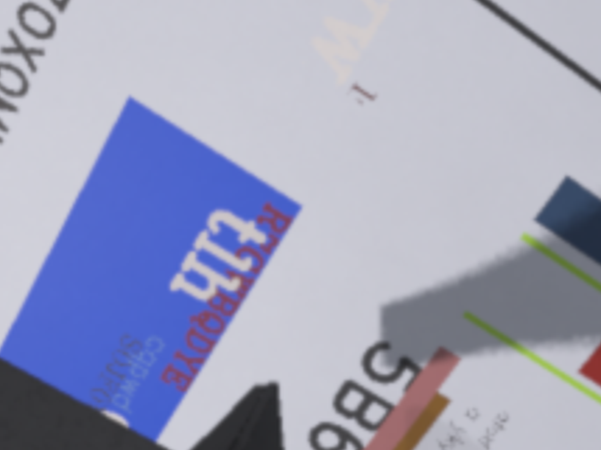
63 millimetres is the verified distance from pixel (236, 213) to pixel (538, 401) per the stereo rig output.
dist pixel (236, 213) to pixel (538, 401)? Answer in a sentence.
A string stretched from pixel (236, 213) to pixel (538, 401) would measure 63 millimetres.

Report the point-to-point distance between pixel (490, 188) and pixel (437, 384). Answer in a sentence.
The straight-line distance between pixel (490, 188) and pixel (437, 384) is 37 millimetres.

